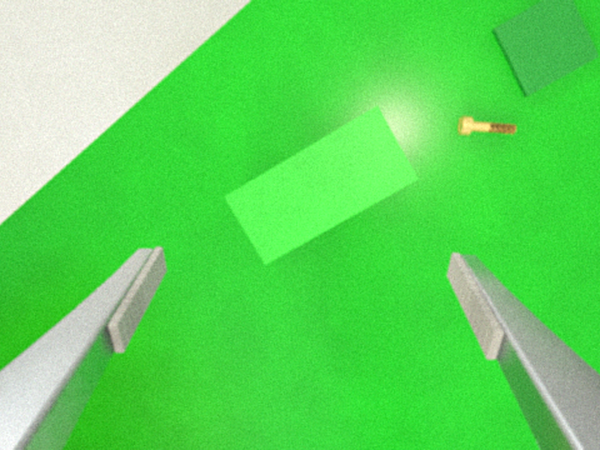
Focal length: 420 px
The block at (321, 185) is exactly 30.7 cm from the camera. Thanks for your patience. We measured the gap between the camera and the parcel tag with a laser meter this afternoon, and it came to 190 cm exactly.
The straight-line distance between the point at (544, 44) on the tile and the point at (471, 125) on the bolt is 8.3 cm.
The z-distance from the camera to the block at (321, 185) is 30.7 cm.
